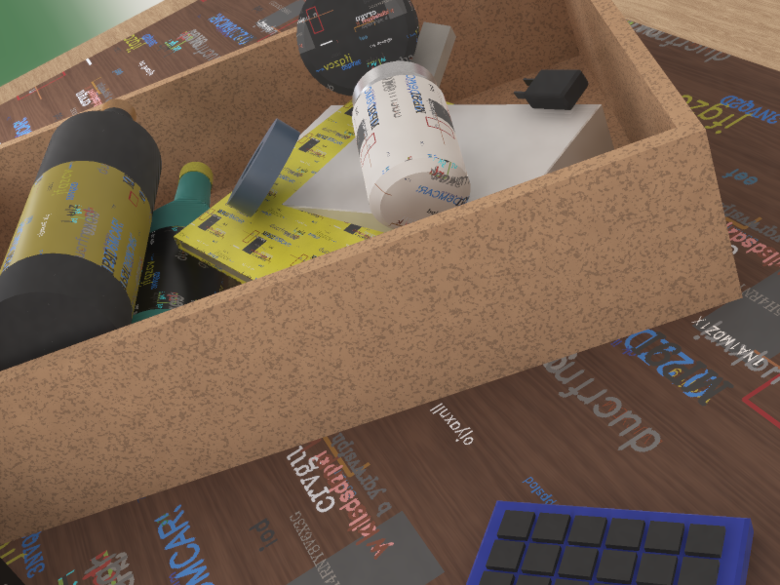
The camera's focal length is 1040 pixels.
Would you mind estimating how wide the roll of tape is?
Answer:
0.9 inches
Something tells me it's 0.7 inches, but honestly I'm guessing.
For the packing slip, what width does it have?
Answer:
0.9 inches
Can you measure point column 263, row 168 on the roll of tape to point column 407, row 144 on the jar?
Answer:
5 inches
